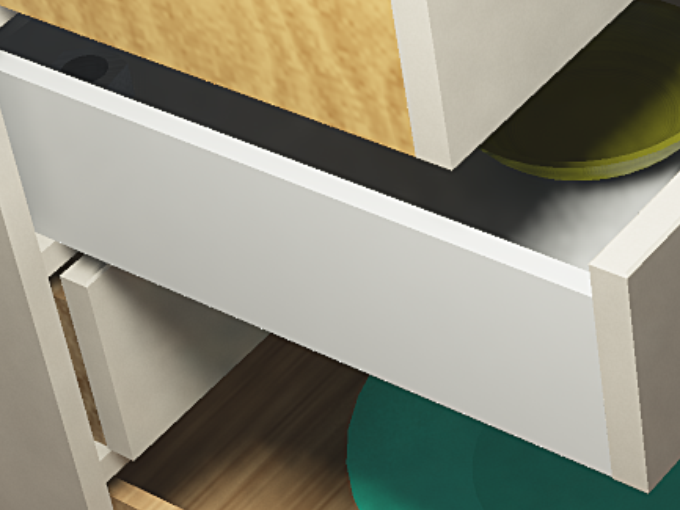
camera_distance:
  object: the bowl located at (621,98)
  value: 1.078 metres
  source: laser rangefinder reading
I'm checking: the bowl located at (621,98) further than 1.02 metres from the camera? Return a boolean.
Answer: true
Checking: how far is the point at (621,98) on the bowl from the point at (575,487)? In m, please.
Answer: 0.231 metres
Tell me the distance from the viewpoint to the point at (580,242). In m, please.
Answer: 1.023 metres
